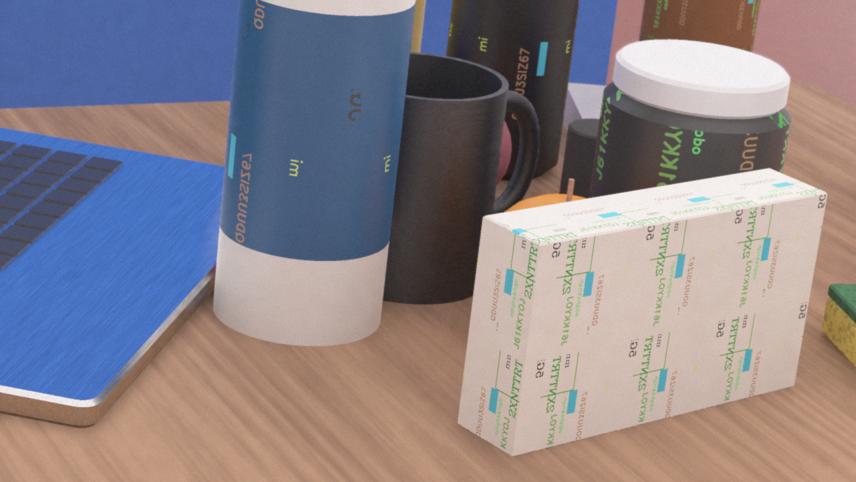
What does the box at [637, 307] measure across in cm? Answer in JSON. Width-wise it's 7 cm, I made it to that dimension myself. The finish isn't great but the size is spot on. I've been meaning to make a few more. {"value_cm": 7}
